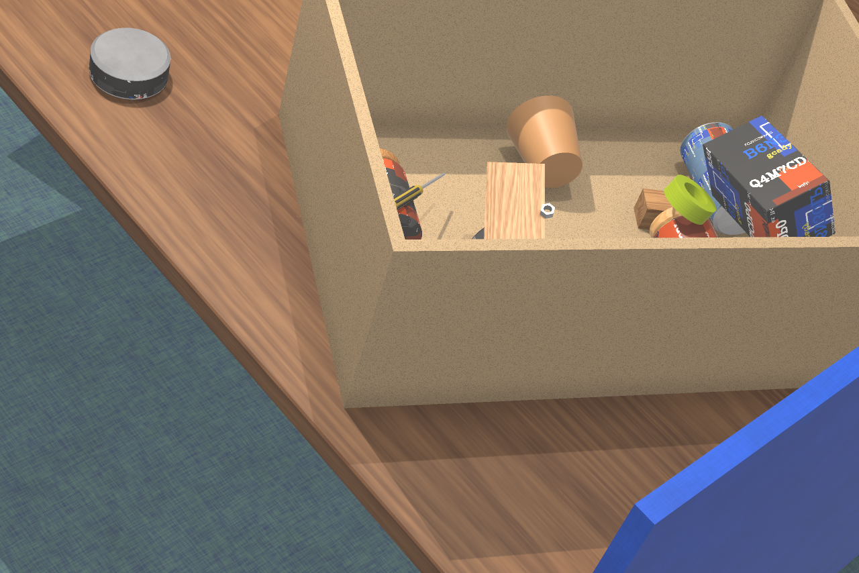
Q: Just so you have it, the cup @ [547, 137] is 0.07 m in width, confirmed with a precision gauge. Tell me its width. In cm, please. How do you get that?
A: True span = 7.0 cm (as stated)
There's nothing to calculate: the width is 7.0 cm.
